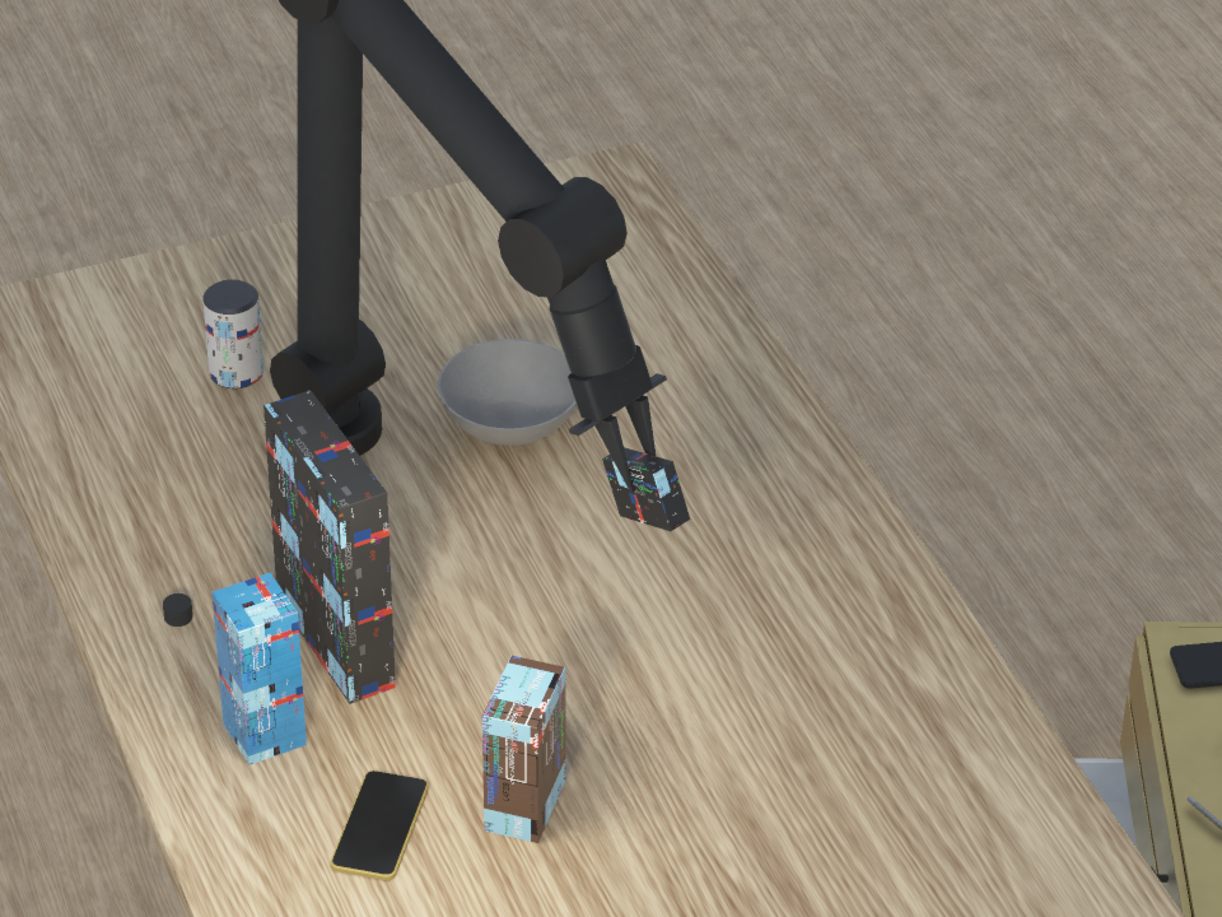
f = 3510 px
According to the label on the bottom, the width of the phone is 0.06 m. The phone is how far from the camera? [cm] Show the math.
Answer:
Physical size = 6.0 cm (from the question)
Edges: (351, 814), (409, 836)
Size in the image = √((409 - 351)² + (836 - 814)²) = 62 px
Depth = focal length · physical size / size in the image = 3510 · 6.0 / 62 = 339.7 cm
